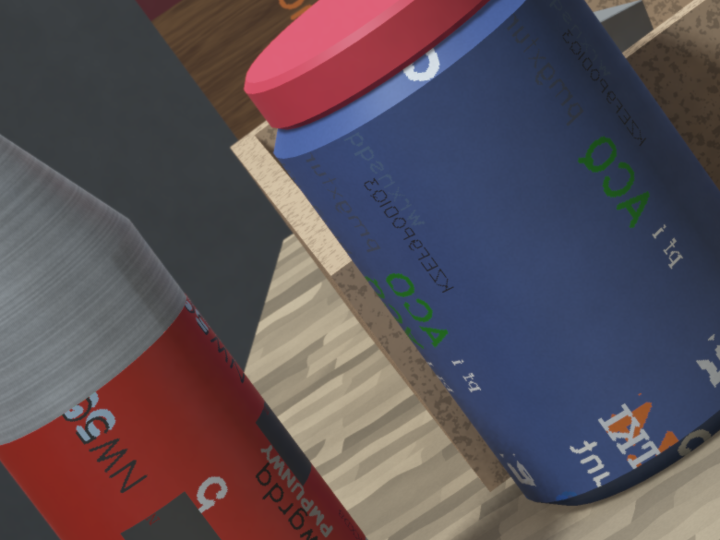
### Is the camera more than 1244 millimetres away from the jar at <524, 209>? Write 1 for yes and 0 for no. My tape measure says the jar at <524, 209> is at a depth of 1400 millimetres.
1.

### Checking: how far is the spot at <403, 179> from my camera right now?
About 1401 millimetres.

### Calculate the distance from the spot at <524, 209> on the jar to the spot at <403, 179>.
About 40 millimetres.

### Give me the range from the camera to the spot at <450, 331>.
About 1426 millimetres.

